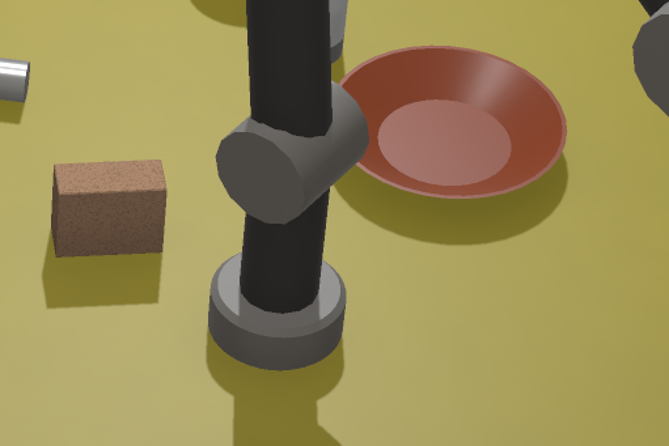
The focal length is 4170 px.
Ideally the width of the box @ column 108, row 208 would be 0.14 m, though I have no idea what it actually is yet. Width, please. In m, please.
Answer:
0.07 m
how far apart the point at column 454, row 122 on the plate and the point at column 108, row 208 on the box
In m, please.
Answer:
0.27 m
